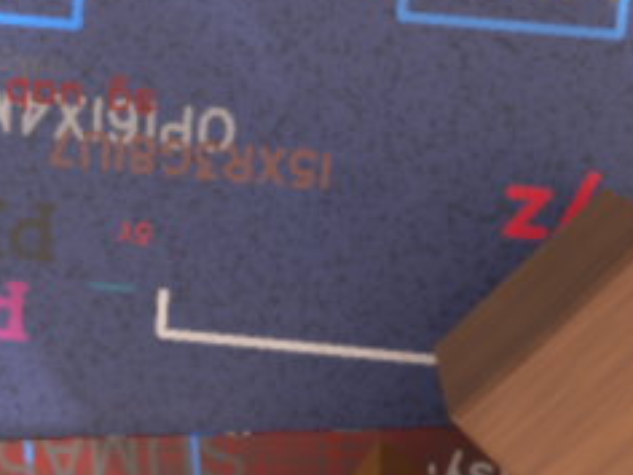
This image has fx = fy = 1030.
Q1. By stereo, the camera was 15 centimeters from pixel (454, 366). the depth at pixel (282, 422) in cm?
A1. 17.5cm.

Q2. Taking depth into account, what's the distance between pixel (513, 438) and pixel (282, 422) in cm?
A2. 5.3cm.

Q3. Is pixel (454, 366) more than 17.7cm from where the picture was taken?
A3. No.

